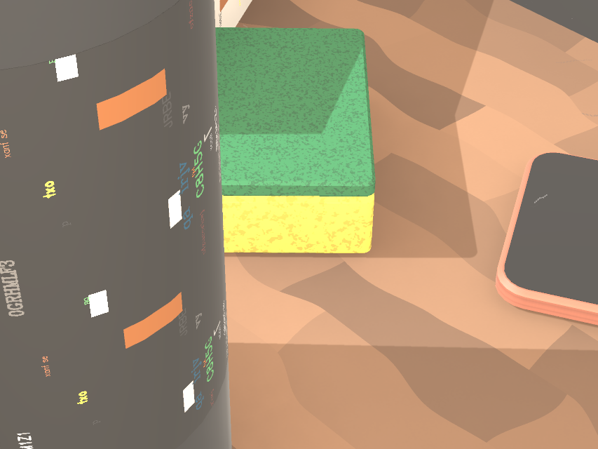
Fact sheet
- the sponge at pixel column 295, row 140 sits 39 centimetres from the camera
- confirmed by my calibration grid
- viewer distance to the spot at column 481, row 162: 43.2 centimetres.
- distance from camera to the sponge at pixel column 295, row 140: 39 centimetres.
